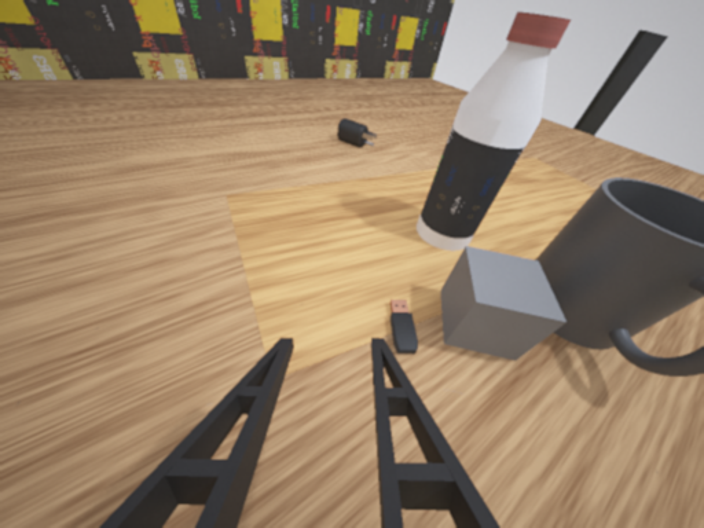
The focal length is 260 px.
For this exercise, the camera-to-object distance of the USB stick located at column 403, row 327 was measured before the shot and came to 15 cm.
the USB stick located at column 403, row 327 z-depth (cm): 15
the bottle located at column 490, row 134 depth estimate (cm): 15.2
